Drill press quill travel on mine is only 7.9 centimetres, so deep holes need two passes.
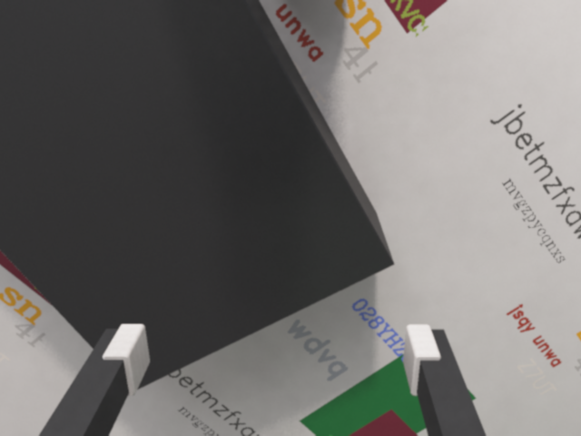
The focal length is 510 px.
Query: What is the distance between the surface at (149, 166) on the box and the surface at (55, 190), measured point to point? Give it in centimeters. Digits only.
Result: 4
